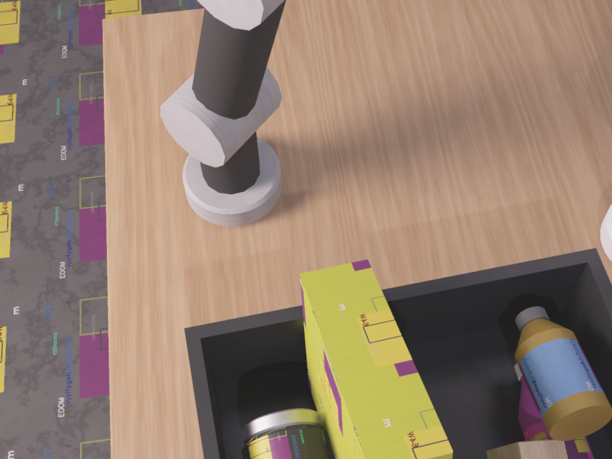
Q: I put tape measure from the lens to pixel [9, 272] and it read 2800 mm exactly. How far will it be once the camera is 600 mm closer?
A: 2200 mm
